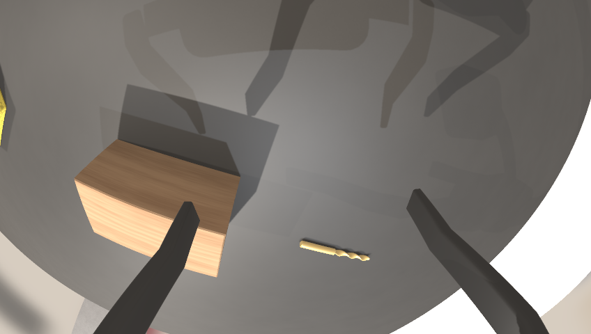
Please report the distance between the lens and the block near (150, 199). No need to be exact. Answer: 9 cm.
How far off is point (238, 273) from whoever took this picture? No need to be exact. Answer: 20 cm.
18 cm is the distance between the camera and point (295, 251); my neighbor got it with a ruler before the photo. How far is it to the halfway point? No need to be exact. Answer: 9 cm.
